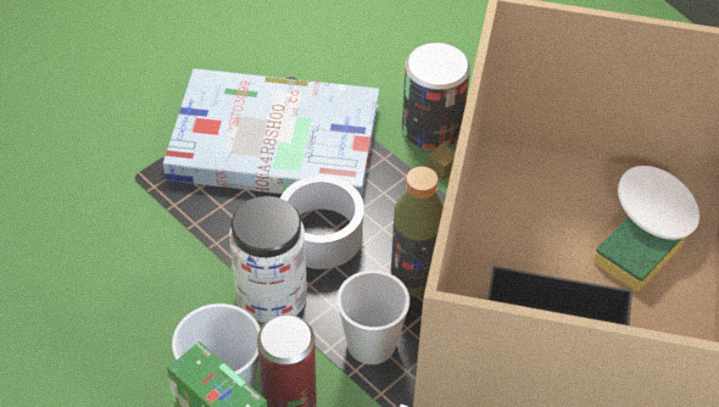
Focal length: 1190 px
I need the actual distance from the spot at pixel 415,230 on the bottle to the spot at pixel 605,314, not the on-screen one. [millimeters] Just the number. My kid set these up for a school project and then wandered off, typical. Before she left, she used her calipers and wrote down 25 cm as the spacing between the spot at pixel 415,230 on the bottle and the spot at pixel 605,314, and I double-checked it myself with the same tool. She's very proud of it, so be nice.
250
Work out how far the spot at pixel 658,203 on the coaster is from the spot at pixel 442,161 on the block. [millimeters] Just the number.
267
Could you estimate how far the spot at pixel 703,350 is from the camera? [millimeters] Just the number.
1071
